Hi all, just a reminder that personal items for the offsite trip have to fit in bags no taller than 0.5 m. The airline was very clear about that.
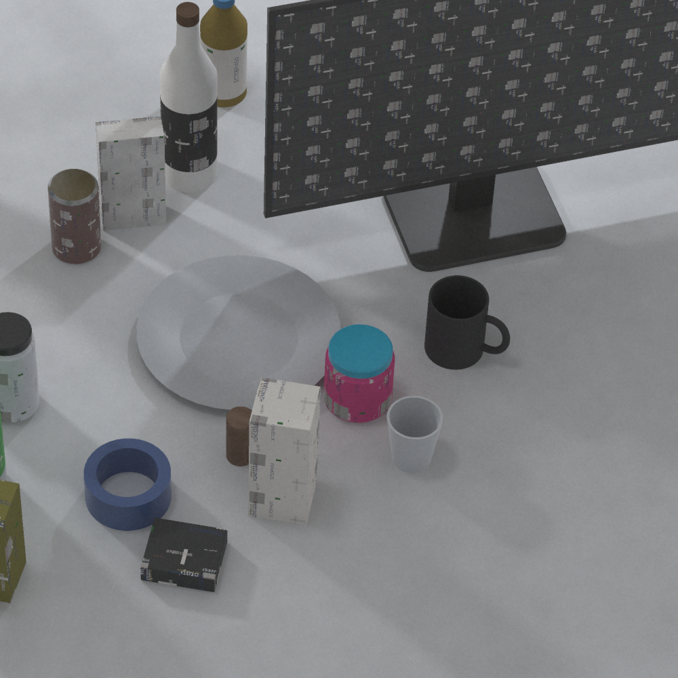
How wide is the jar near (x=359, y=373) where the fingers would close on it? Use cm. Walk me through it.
Depth ≈ 345.2 cm
Edges: (325, 370), (393, 375)
Span in the image = √((393 - 325)² + (375 - 370)²) = 68 px
Focal length ≈ 2750 px
Real span = depth · span in the image / focal length = 345.2 · 68 / 2750 = 8.5 cm
